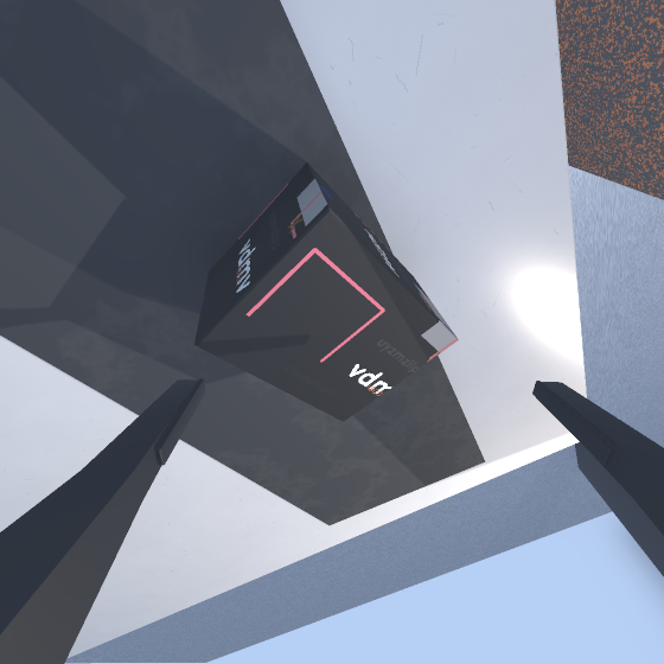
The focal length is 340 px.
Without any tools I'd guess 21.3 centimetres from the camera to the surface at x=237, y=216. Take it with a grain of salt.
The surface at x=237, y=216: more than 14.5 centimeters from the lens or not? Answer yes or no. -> Yes
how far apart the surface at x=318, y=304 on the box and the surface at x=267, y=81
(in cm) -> About 9.6 centimeters
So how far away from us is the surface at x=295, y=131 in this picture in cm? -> About 15.5 centimeters
